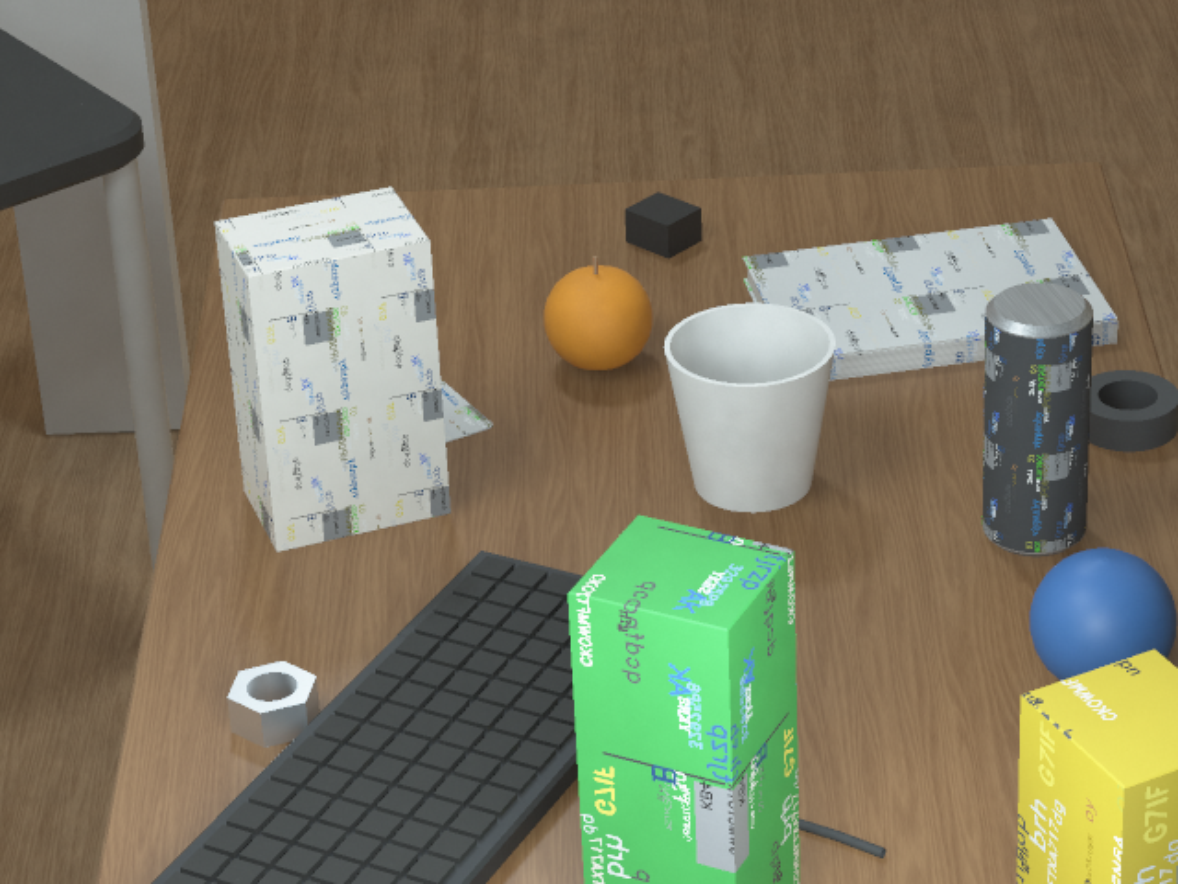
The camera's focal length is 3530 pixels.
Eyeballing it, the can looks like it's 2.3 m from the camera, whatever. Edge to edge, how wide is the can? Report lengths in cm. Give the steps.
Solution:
Depth: about 176.6 cm
Endpoints: (983, 418), (1088, 419)
Size in pixels = sqrt((1088 - 983)^2 + (419 - 418)^2) = 105 px
Actual size = depth * size in pixels / focal length = 176.6 * 105 / 3530 = 5.3 cm
